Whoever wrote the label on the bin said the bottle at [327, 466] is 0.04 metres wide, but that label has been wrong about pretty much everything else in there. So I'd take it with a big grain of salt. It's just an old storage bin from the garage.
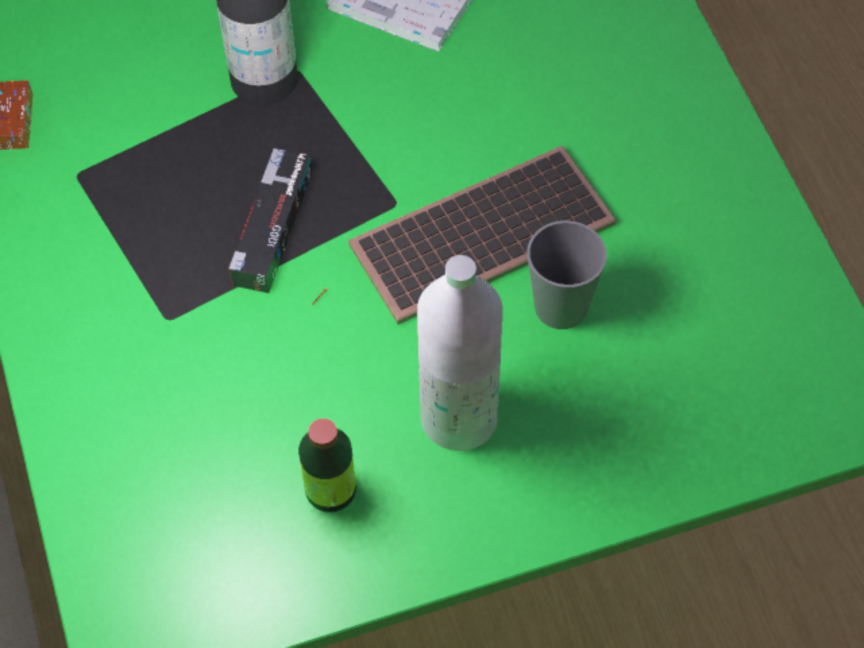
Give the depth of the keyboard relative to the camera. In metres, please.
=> Around 2.04 metres.
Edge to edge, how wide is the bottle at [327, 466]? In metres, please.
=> Approximately 0.05 metres.
